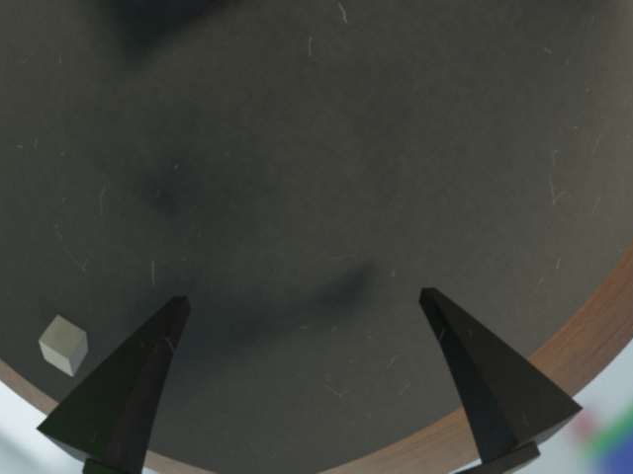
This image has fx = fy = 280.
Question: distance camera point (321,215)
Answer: 14.9 cm

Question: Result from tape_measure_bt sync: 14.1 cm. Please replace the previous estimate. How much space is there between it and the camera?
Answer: 14.1 cm

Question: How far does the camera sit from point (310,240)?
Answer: 14.7 cm

